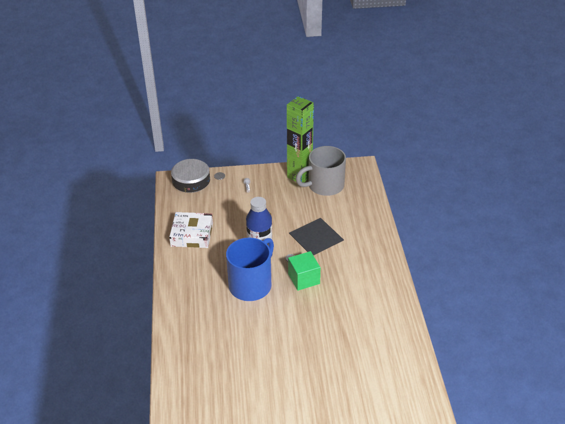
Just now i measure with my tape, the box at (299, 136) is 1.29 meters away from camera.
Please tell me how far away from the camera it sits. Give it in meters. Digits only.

1.29

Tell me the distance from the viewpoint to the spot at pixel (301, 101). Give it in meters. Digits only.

1.27

